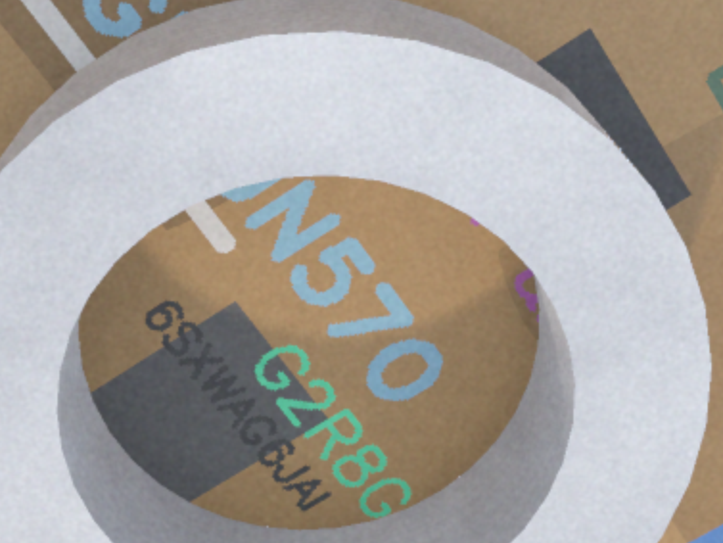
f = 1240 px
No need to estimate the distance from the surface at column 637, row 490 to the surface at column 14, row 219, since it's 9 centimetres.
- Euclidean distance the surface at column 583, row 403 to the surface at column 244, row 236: 5 centimetres
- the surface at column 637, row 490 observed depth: 17 centimetres
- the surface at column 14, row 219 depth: 15 centimetres
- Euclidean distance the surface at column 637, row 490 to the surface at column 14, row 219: 9 centimetres
